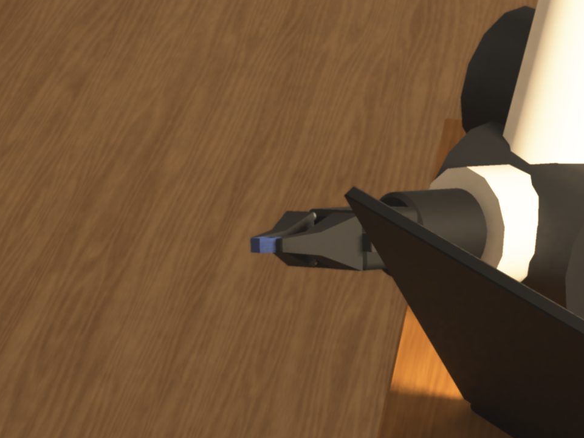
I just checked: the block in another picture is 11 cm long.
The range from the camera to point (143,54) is 408 cm.
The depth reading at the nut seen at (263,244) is 138 cm.
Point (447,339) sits 135 cm from the camera.
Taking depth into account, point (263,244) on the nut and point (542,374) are 20 cm apart.
